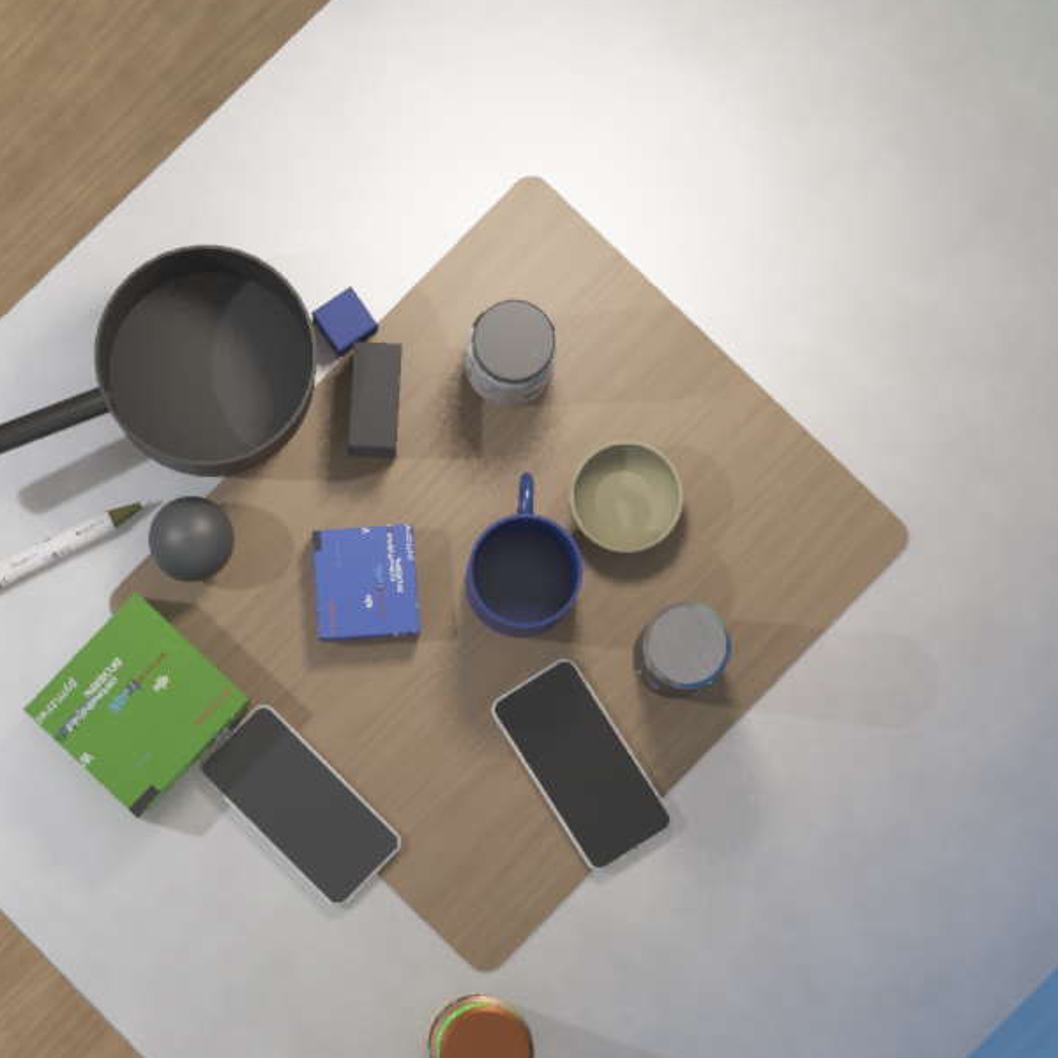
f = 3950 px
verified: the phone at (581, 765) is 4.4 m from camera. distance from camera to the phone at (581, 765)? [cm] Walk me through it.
Distance from the camera ≈ 440.0 cm (from the question)
No estimate is needed, so the answer is 440.0 cm.
